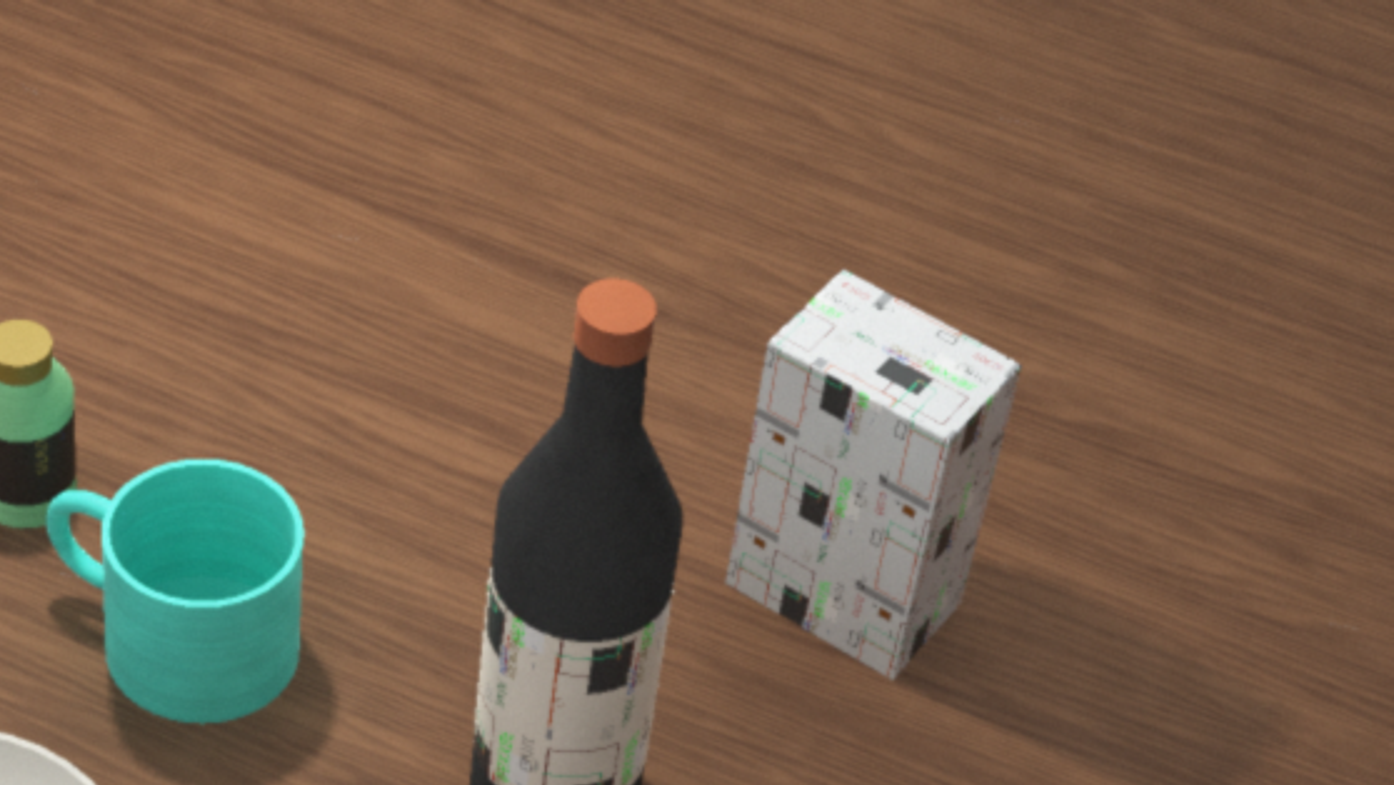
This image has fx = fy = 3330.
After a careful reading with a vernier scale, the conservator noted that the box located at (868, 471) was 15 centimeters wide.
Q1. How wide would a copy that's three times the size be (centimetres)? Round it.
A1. 45 centimeters

